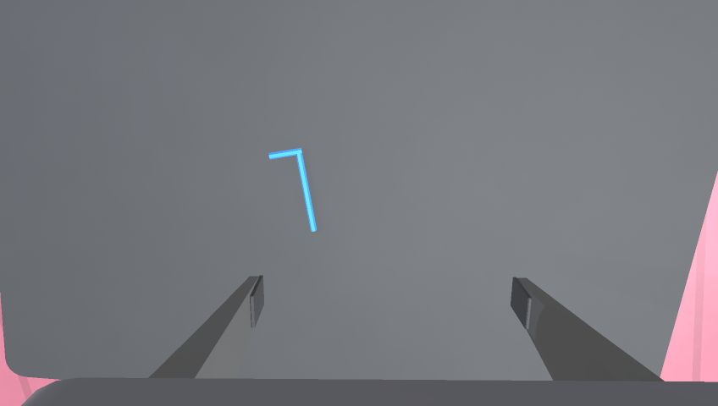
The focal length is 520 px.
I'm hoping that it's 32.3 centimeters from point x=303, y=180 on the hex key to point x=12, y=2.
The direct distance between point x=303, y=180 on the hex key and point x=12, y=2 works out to 16.9 centimeters.
